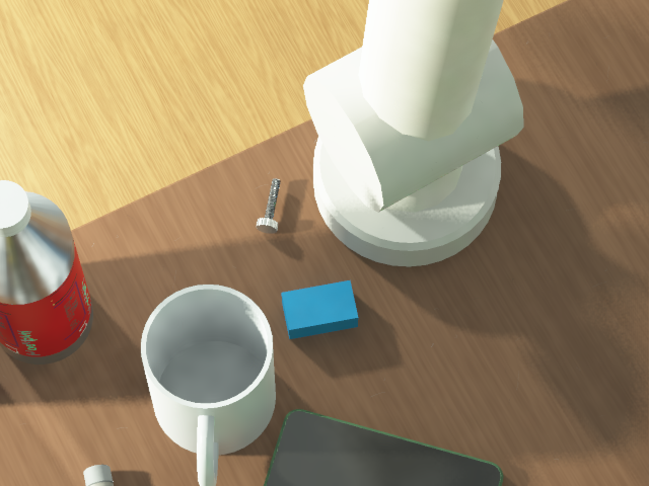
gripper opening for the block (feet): 0.1
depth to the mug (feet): 4.2
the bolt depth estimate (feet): 4.3
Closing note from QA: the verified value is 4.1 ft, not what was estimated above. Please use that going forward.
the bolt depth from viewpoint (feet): 4.1
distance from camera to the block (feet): 4
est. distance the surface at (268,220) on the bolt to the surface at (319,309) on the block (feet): 0.2
